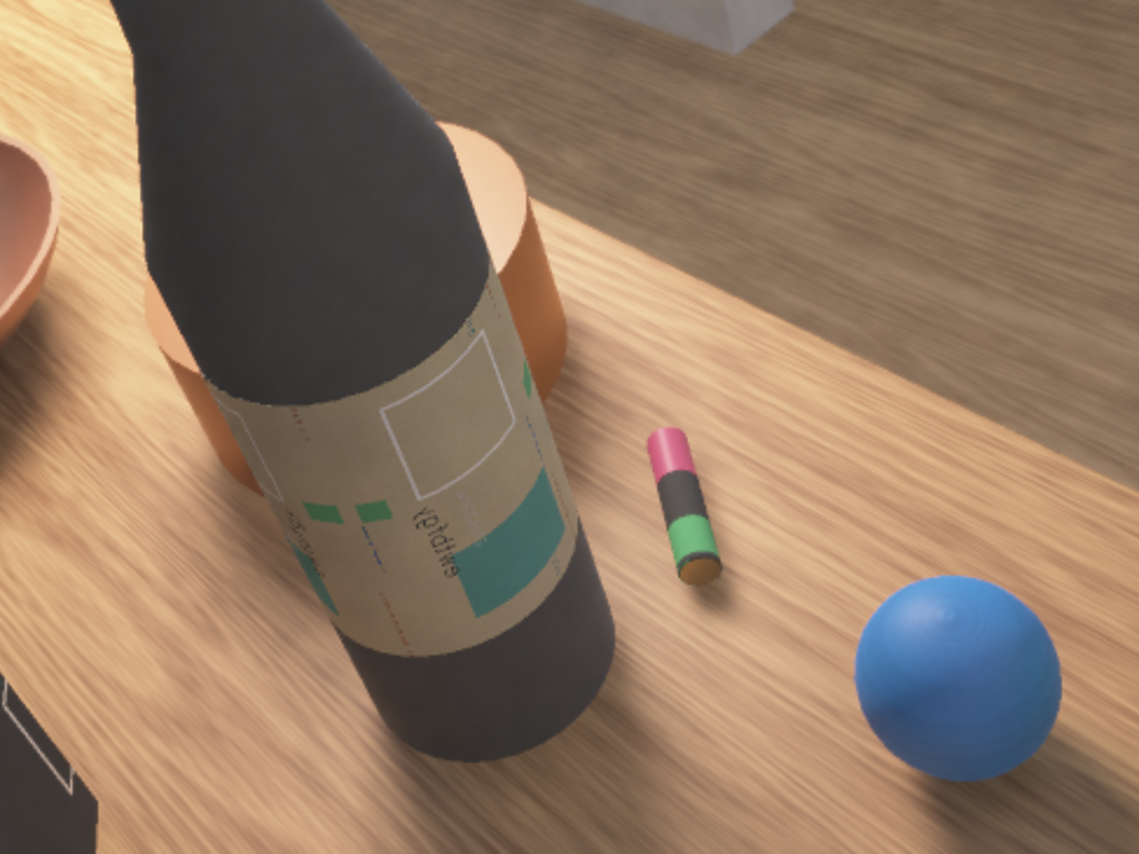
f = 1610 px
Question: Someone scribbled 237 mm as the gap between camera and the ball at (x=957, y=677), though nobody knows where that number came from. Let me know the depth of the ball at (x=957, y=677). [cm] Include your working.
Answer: Real size ≈ 3.8 cm
Opposite edges: (854, 678), (1060, 678)
Apparent size = 1060 − 854 = 206 px
Depth = focal length × real size ÷ apparent size = 1610 × 3.8 ÷ 206 = 29.7 cm
